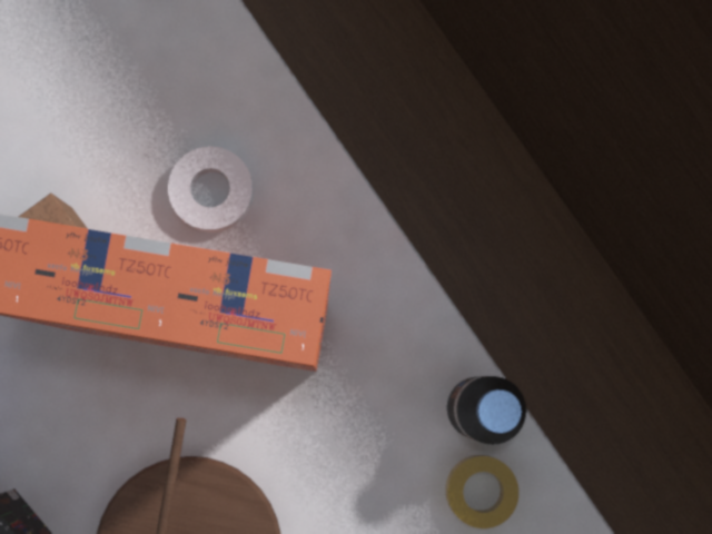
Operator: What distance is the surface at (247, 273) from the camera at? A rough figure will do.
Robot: 66 cm
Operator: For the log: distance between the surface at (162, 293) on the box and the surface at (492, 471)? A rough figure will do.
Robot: 37 cm
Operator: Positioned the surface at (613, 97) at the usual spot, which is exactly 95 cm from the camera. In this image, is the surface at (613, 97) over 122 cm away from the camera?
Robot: No
